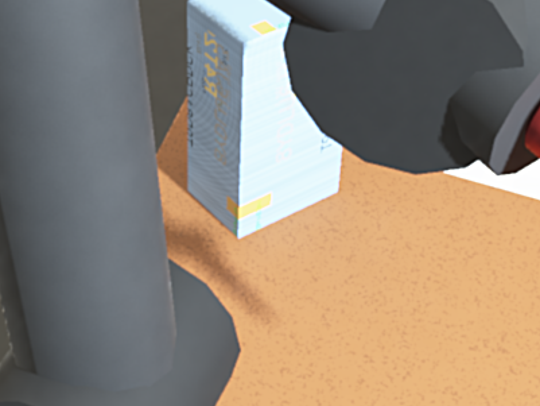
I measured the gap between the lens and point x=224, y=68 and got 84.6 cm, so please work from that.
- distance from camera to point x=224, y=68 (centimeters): 84.6
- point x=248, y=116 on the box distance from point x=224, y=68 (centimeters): 3.7
